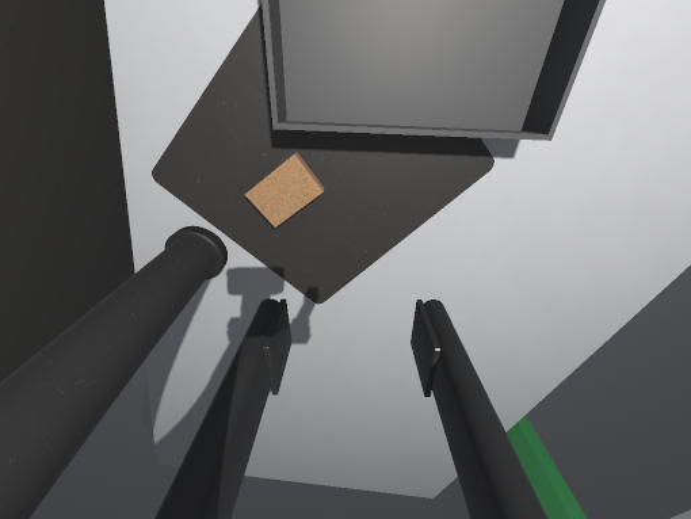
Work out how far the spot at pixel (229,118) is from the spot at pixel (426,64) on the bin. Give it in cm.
Roughly 25cm.
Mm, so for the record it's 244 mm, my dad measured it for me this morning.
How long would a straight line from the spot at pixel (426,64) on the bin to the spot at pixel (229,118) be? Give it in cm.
I get 24.4cm.
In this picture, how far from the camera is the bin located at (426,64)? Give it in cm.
The camera is 30.4cm from the bin located at (426,64).
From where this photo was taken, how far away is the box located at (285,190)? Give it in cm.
It's 35.6cm away.
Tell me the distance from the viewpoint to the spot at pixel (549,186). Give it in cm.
The depth is 38cm.
